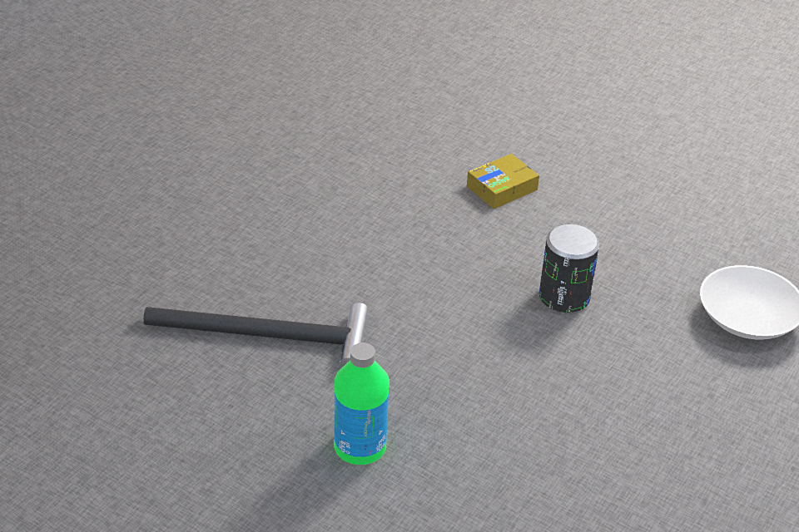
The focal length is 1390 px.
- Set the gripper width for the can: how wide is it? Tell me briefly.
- roughly 0.07 metres
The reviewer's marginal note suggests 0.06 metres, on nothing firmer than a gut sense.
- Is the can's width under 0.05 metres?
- no
